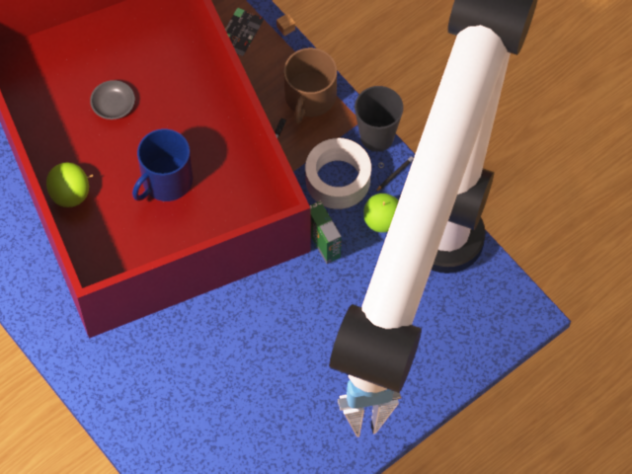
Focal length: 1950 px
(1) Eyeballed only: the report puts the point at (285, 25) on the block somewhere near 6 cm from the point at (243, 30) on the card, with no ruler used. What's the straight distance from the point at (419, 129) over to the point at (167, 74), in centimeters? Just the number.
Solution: 106
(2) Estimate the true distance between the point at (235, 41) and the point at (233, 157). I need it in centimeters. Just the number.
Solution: 23
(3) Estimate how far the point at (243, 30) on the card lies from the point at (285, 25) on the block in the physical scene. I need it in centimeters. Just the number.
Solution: 8
